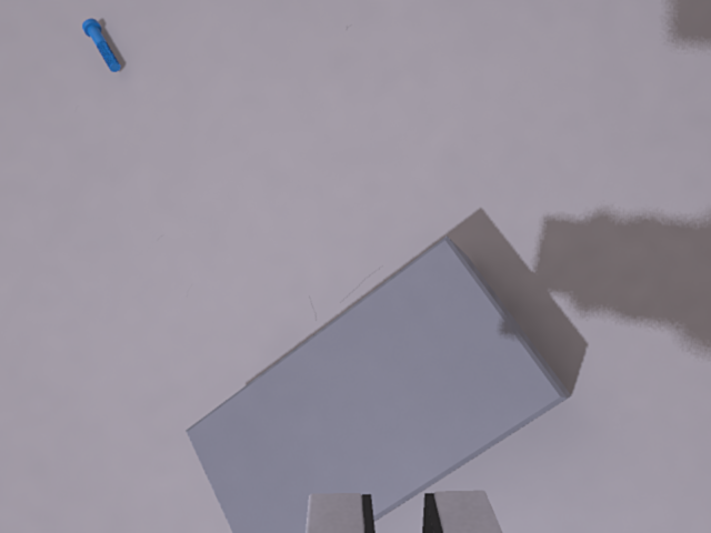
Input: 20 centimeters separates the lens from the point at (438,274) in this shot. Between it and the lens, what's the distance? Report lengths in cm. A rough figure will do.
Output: 20
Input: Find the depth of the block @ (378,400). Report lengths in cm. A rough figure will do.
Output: 20
